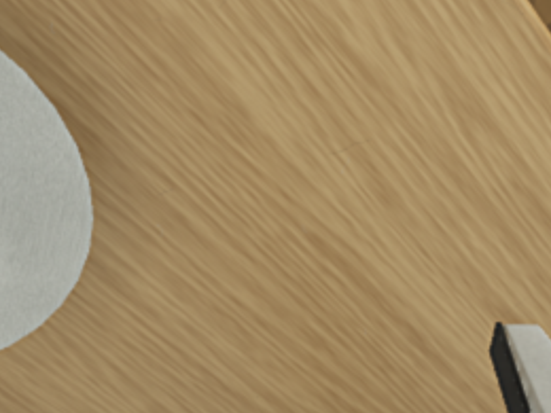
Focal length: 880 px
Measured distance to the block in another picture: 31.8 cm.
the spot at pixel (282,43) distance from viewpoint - 24.8 cm
